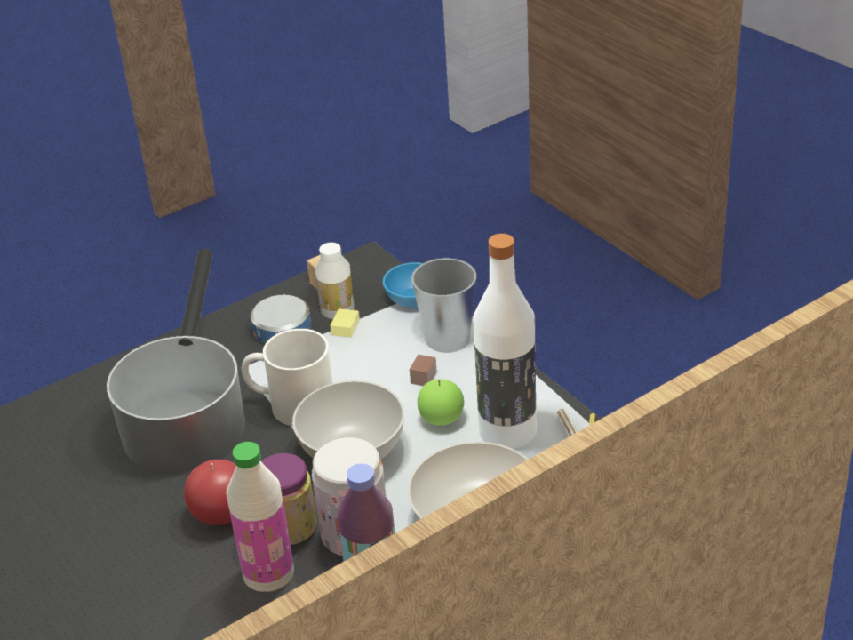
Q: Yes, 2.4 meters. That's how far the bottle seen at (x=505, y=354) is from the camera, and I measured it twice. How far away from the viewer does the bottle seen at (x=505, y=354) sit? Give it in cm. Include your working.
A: Depth ≈ 240.0 cm (given)
So the depth is 240.0 cm.
